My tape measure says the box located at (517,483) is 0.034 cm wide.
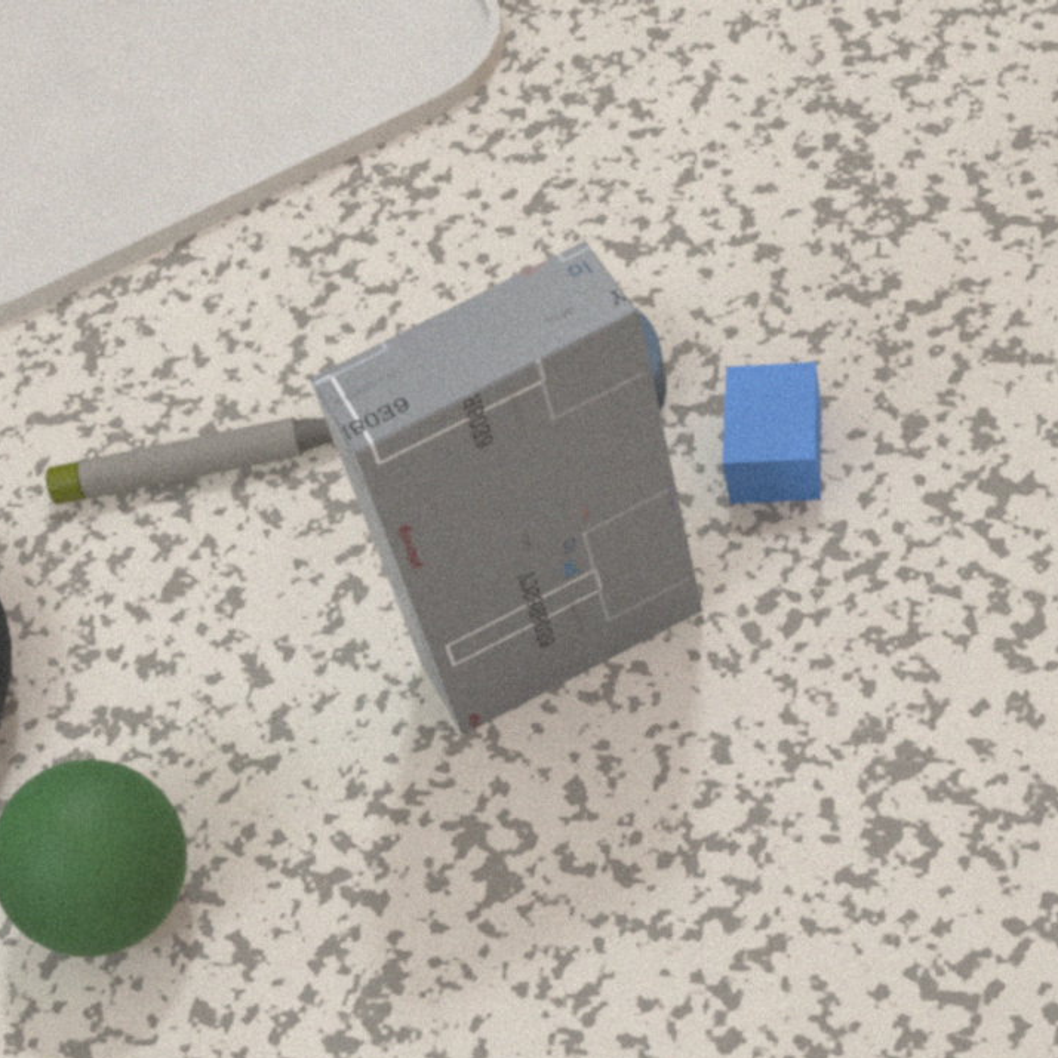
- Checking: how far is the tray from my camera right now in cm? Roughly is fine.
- 110 cm.
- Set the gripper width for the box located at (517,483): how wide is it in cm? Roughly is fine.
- About 10 cm, going by the photo. Is 0.034 cm a typo?
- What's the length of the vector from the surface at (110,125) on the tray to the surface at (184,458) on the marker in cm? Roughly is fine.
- 21 cm.
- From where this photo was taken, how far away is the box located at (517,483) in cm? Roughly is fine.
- 79 cm.
